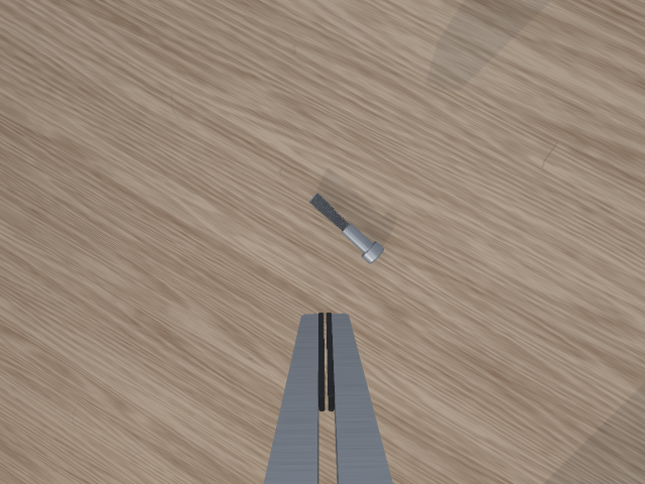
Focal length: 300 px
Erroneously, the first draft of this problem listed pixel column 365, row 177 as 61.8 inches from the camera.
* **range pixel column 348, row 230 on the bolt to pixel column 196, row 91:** 4.9 inches
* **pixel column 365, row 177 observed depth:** 6.9 inches
